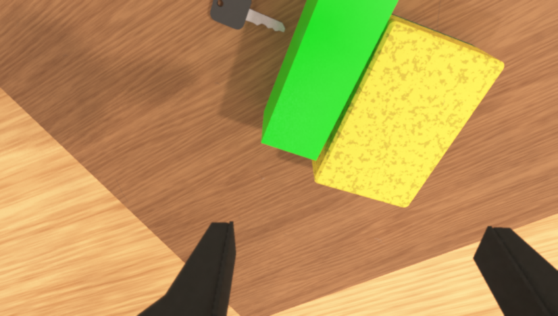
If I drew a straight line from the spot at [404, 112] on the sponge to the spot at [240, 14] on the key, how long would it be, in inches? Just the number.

4.6

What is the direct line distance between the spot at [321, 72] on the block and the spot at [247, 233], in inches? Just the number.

7

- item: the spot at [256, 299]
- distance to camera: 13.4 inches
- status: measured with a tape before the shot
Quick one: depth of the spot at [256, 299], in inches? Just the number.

13.4

